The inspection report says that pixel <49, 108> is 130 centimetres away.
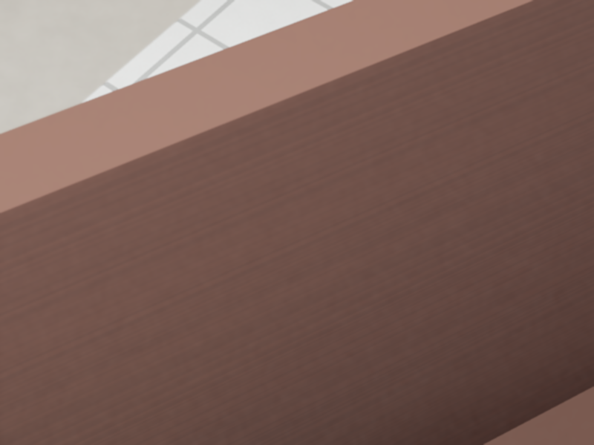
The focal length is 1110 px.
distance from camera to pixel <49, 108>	130 centimetres.
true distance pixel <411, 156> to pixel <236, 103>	3.6 centimetres.
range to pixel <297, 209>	15.7 centimetres.
